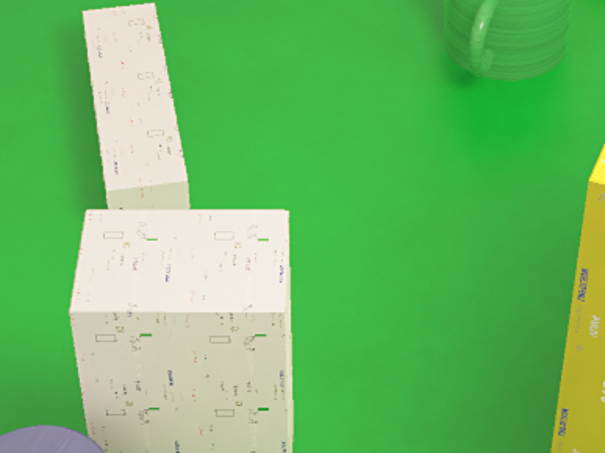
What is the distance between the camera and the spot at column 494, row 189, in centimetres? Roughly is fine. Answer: 108 centimetres
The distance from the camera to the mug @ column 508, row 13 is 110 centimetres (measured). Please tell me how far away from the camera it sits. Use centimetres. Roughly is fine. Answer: 110 centimetres
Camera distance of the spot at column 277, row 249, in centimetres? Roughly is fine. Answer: 80 centimetres
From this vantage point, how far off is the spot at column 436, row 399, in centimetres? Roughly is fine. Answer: 94 centimetres
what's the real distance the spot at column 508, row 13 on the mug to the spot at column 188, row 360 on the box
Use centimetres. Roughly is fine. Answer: 41 centimetres
